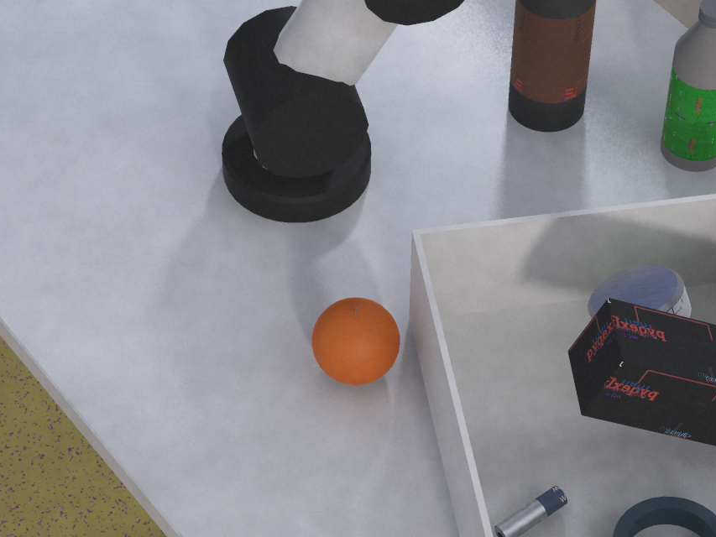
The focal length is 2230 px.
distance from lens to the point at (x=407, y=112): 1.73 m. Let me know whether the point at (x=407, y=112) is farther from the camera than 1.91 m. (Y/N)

N

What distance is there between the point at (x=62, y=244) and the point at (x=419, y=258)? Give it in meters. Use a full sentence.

The Euclidean distance from the point at (x=62, y=244) to the point at (x=419, y=258) measures 0.29 m.

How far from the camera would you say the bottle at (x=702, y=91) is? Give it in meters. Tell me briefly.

The camera depth at the bottle at (x=702, y=91) is 1.63 m.

